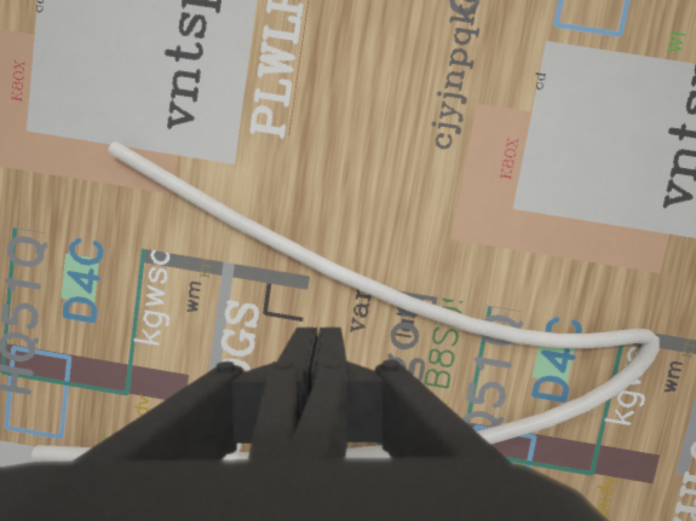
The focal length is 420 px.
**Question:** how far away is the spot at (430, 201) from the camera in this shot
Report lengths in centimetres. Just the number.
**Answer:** 17.3

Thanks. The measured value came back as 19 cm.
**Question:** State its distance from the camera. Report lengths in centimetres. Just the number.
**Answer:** 19

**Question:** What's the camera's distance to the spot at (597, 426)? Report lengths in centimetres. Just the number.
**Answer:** 19.9

